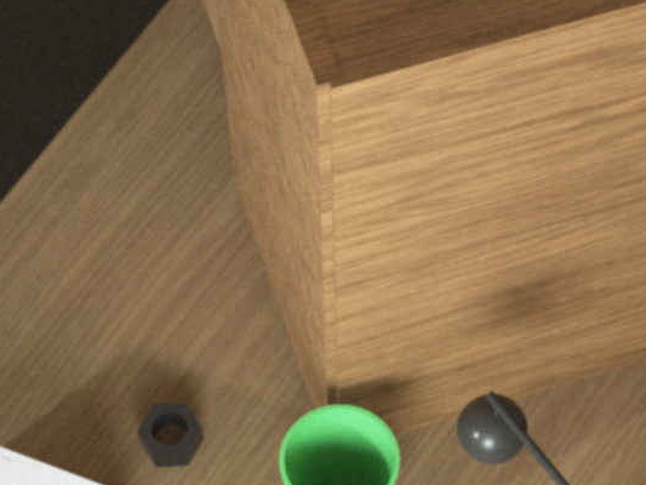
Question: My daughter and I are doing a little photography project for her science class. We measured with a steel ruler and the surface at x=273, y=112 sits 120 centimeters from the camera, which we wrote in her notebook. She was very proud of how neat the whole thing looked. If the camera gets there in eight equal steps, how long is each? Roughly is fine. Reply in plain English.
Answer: That would be 15 centimeters.

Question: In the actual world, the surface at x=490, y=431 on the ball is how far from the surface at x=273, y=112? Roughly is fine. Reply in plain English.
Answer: Taking depth into account, the surface at x=490, y=431 on the ball and the surface at x=273, y=112 are 22 centimeters apart.

